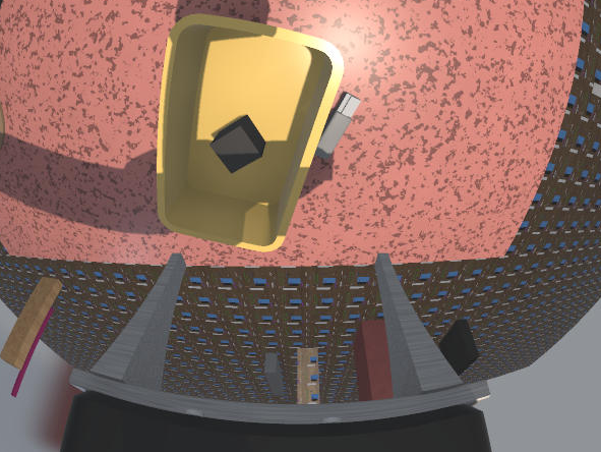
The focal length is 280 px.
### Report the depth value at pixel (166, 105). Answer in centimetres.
13.7

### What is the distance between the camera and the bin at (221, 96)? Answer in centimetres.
18.4

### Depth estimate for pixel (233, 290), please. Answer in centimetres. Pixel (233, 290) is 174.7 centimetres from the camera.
174.7

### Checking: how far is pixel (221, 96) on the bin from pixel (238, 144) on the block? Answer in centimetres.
4.1

